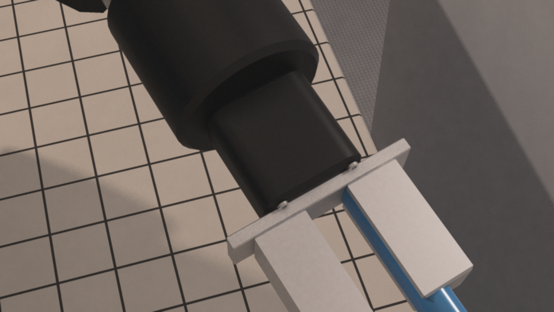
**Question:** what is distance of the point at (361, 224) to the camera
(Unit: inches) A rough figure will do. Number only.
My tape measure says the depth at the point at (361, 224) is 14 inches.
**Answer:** 14

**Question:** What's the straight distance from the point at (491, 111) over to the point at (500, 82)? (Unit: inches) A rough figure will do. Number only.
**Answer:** 2

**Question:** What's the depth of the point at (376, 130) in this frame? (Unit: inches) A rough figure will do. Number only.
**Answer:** 55

